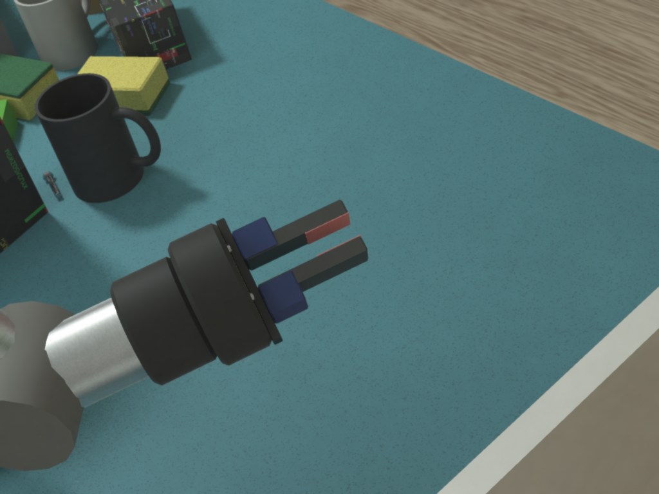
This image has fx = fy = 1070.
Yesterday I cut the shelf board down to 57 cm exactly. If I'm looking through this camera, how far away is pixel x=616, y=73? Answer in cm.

219 cm.

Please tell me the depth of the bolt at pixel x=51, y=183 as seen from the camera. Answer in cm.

105 cm.

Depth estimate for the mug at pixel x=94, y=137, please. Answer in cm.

98 cm.

